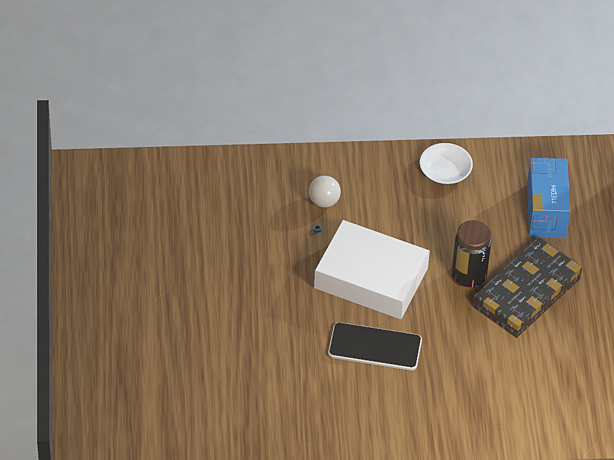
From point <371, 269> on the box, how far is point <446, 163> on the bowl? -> 1.1 feet
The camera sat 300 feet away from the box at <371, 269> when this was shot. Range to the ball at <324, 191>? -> 16.5 feet
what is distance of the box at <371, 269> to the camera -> I think there's been a mix-up: it looks like 16.1 feet, not 300 feet.
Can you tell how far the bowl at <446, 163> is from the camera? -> 16.8 feet
